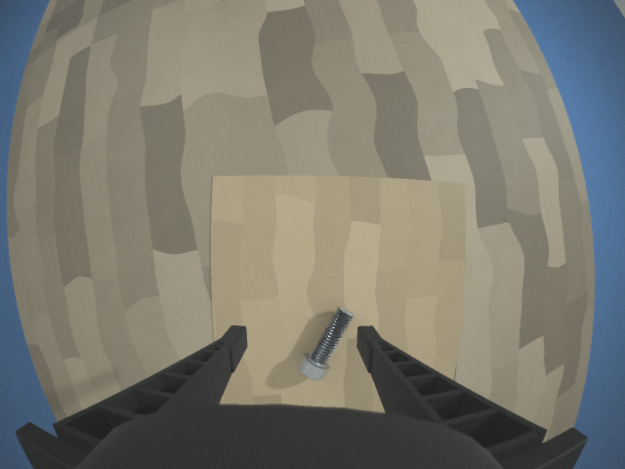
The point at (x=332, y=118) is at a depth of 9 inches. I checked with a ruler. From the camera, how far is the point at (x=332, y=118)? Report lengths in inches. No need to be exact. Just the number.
9
